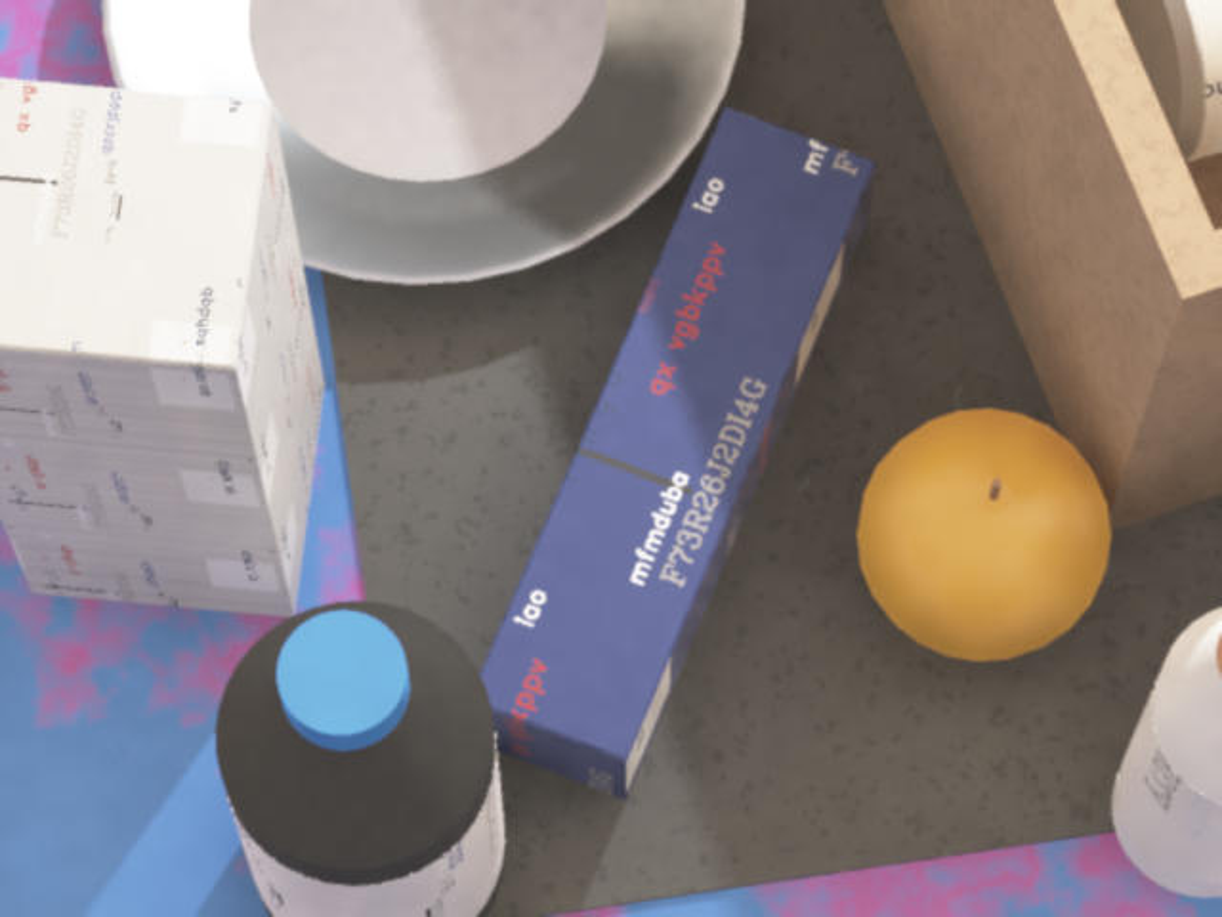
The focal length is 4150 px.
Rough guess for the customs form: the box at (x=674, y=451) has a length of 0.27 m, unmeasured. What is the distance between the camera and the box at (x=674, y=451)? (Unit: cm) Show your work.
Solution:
True size ≈ 18.7 cm
Endpoints: (541, 766), (802, 136)
Apparent size = √((802 - 541)² + (766 - 136)²) = 682 px
Depth = focal length · true size / apparent size = 4150 · 18.7 / 682 = 113.8 cm
